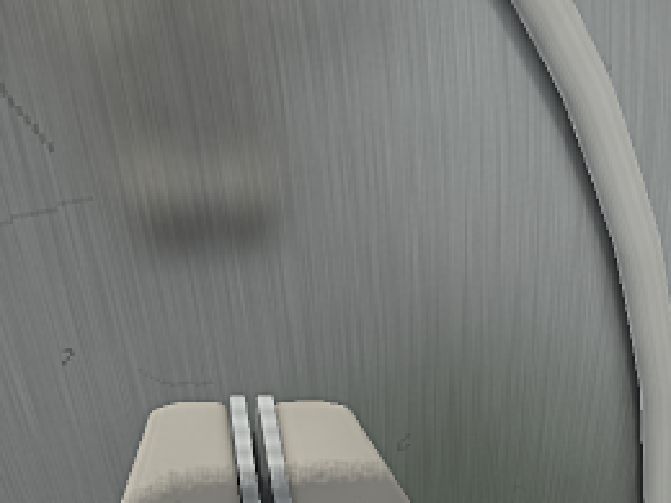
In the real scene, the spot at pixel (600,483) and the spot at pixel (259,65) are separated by 3.2 in, point to point.
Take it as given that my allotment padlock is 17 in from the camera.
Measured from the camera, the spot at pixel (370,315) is 4.1 in away.
